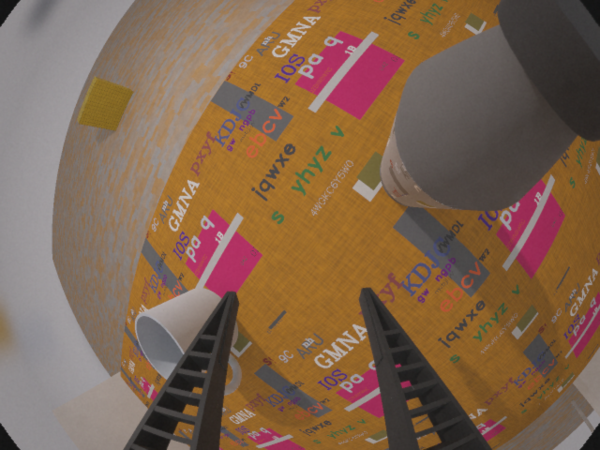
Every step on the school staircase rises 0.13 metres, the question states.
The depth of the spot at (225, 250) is 0.23 metres.
